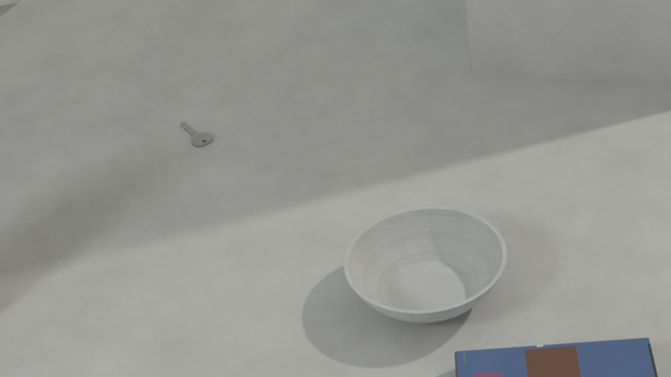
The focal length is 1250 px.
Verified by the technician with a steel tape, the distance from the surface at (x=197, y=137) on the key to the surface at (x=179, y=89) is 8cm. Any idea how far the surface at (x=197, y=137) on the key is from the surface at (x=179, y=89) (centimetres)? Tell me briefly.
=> 8 cm, going by the figure you gave.
